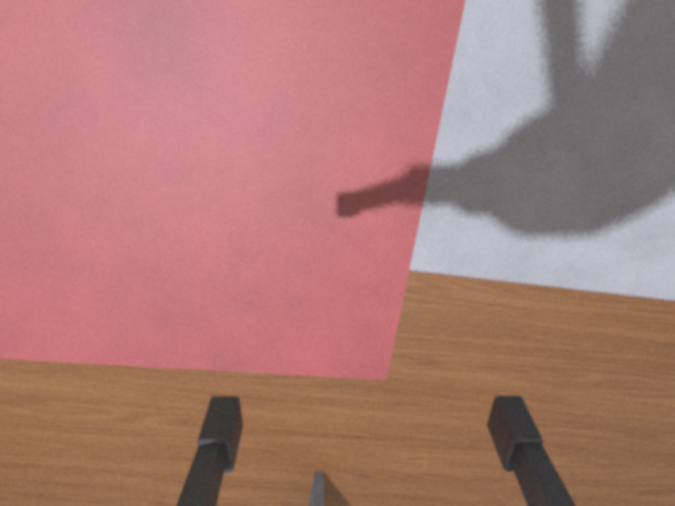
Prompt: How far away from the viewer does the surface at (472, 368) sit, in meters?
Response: around 1.429 m

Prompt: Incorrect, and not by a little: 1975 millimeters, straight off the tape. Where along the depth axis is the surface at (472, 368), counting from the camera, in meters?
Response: 1.975 m

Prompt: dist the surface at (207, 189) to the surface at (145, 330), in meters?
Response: around 0.14 m

